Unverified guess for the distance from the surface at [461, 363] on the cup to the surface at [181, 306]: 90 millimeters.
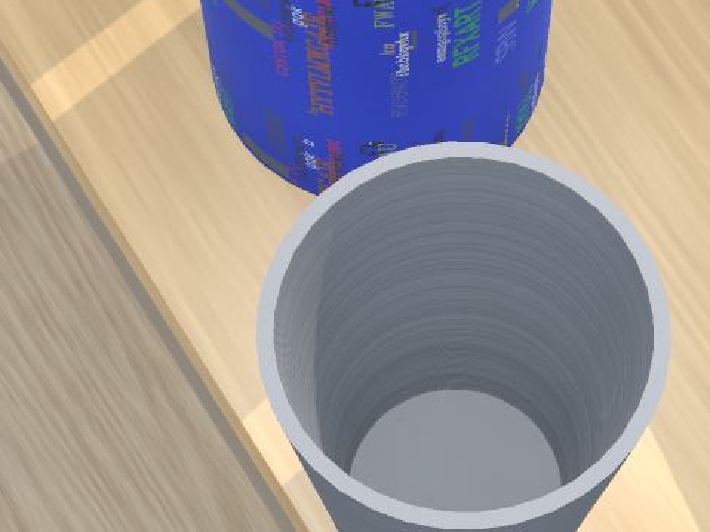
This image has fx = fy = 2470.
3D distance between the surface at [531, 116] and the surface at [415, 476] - 89 millimeters
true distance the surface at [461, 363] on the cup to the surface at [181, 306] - 65 millimeters
